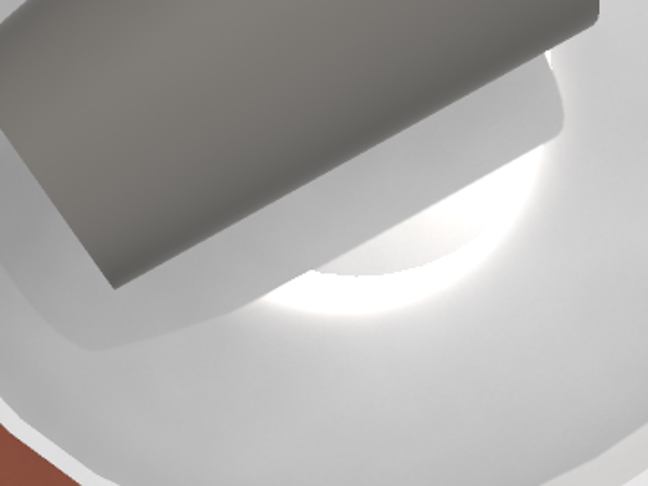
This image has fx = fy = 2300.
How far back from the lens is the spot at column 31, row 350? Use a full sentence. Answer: The depth of the spot at column 31, row 350 is 416 mm.
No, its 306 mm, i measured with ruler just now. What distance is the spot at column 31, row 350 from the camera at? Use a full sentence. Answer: The camera depth at the spot at column 31, row 350 is 306 mm.
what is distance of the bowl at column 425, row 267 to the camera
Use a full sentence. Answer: In camera coordinates, the bowl at column 425, row 267 has a depth of 328 mm.
